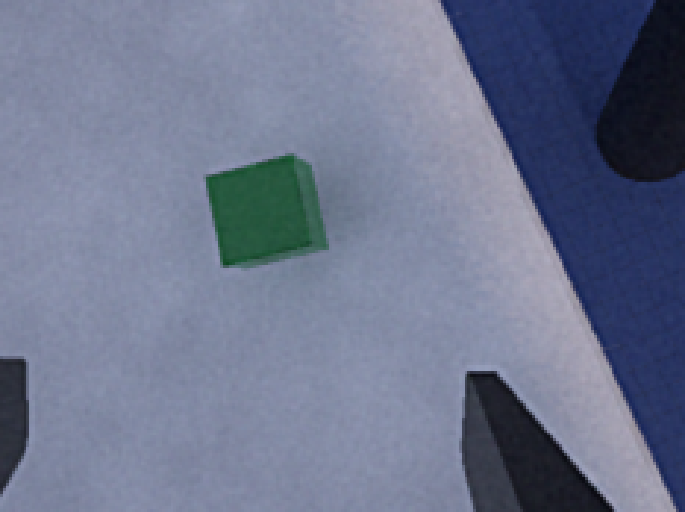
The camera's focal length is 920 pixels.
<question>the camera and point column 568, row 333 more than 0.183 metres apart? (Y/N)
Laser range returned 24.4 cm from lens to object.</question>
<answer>Y</answer>
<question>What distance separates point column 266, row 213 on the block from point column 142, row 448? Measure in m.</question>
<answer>0.079 metres</answer>
